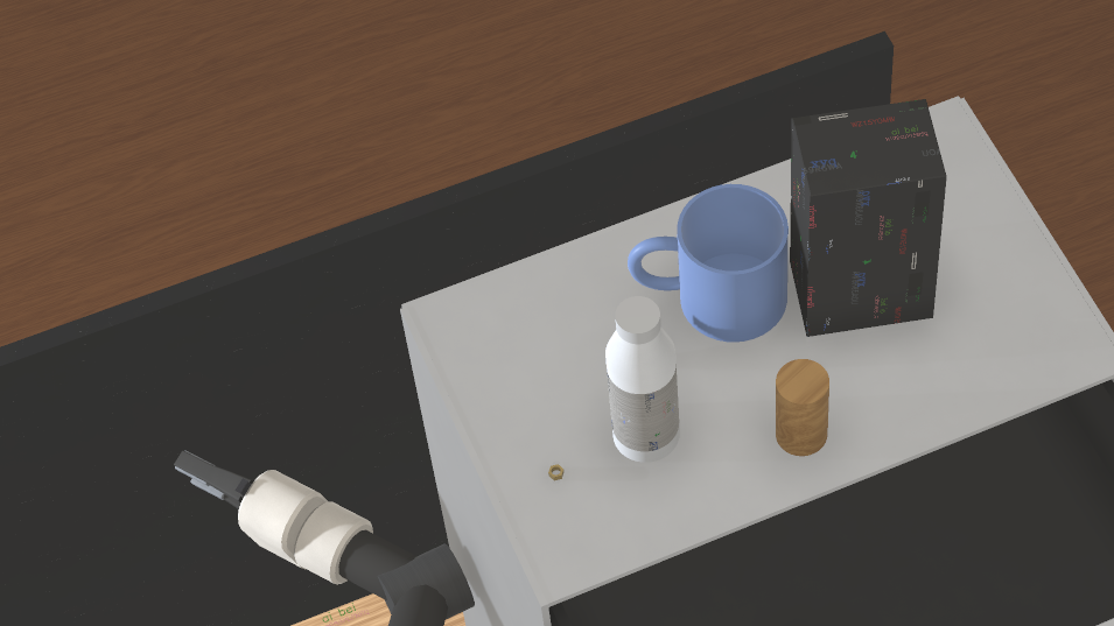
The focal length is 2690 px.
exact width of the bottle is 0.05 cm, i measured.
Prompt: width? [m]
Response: 0.05 cm can't be right. It looks like about 0.05 meters.

